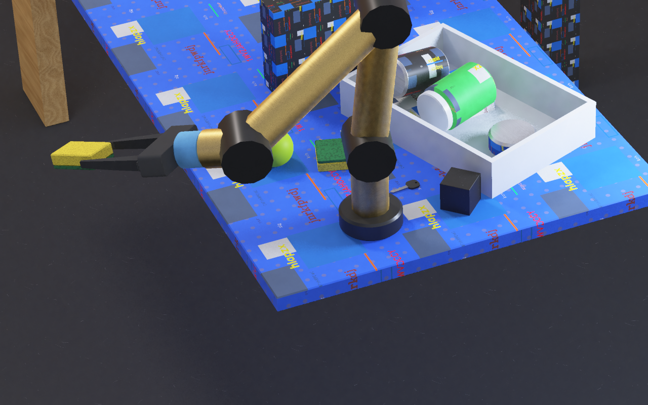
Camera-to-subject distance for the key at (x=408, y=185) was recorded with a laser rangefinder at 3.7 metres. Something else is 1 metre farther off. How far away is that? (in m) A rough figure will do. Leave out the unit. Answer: 4.7
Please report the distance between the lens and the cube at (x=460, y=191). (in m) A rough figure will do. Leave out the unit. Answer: 3.6
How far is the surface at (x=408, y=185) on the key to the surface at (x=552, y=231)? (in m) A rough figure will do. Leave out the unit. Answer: 0.2
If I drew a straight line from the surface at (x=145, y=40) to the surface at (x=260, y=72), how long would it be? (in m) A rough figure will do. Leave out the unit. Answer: 0.2
